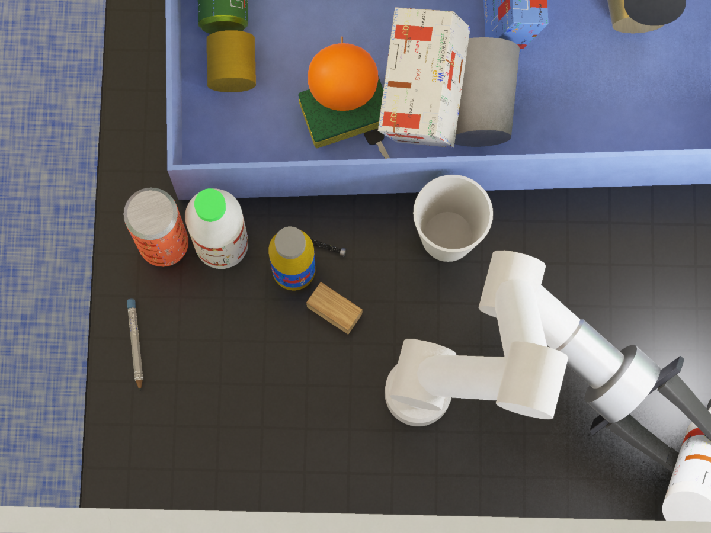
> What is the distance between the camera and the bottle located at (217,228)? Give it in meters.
~1.79 meters
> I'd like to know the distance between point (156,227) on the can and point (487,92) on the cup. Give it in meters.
~0.37 meters
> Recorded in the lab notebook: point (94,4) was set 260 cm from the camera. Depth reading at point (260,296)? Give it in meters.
~1.75 meters
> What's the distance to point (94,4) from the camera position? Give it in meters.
2.6 meters
